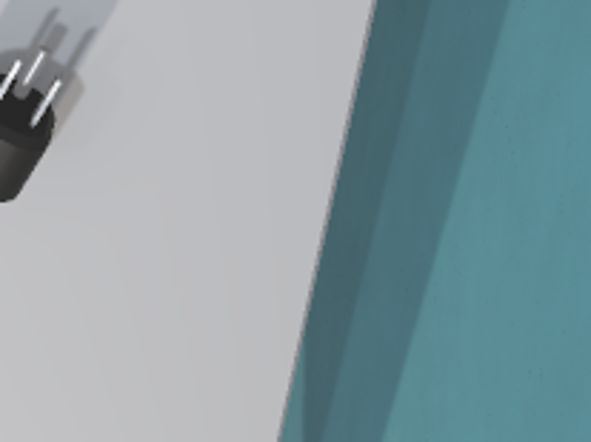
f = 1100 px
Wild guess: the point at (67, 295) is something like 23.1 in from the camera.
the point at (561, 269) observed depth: 14.9 in
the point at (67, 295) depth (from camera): 15.5 in
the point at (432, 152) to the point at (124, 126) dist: 8.9 in
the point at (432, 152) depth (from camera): 21.5 in
